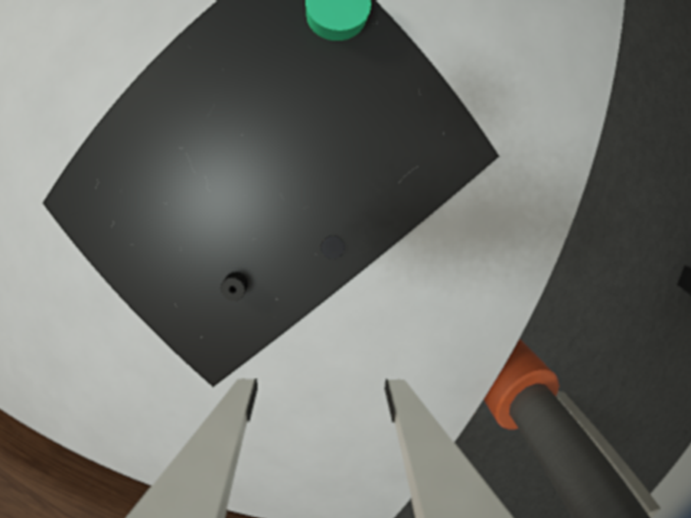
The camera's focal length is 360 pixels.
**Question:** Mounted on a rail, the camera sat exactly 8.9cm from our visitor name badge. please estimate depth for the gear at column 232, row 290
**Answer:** 30.7cm.

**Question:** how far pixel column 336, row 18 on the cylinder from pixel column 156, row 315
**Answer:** 31.7cm.

